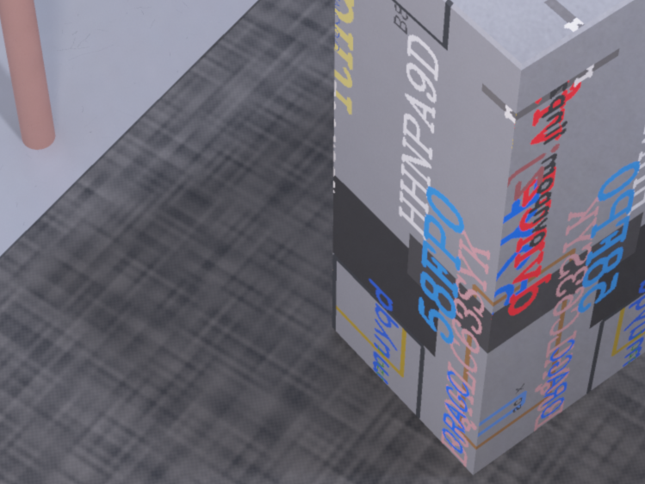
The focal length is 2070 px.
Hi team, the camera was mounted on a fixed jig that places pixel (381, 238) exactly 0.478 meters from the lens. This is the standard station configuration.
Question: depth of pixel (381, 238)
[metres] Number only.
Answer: 0.478

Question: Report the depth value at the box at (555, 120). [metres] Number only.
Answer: 0.408

